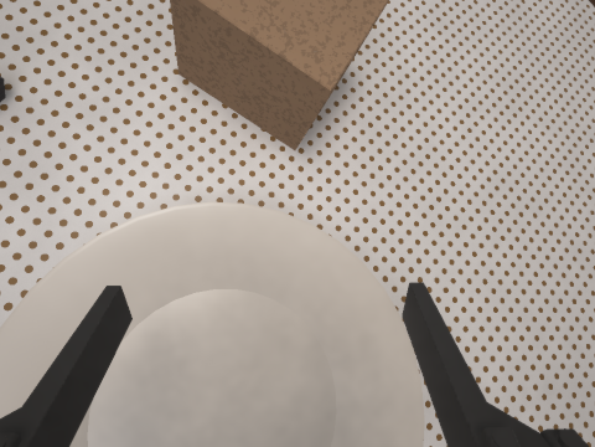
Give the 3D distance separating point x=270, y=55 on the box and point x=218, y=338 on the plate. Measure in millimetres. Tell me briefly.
Roughly 174 mm in a straight line.

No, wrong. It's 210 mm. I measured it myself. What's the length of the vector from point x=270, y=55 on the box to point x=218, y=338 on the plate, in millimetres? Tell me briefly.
From what you told me, 210 mm.

